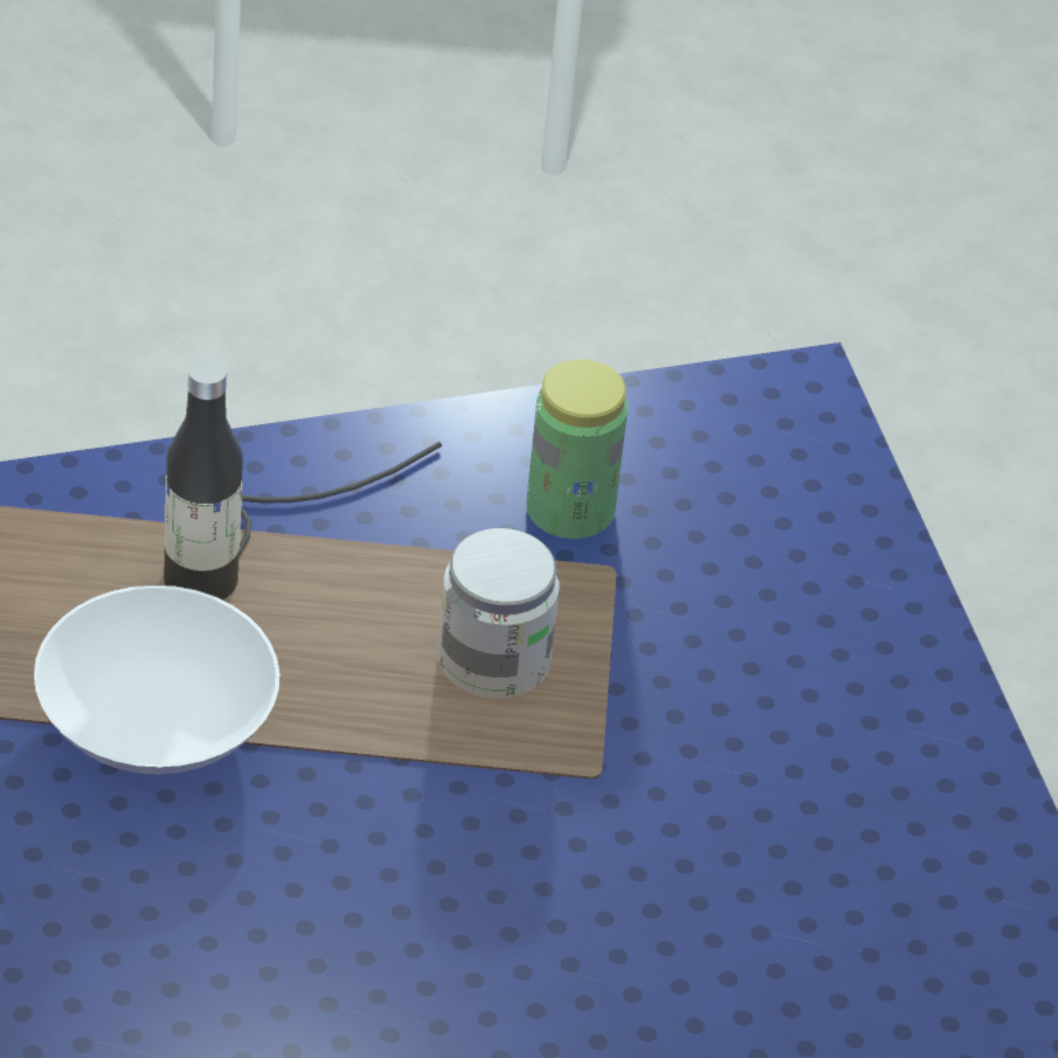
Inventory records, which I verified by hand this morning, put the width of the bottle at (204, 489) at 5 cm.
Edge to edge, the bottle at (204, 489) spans 5 cm.
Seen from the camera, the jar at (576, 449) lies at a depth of 314 cm.
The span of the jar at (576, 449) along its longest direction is 13 cm.
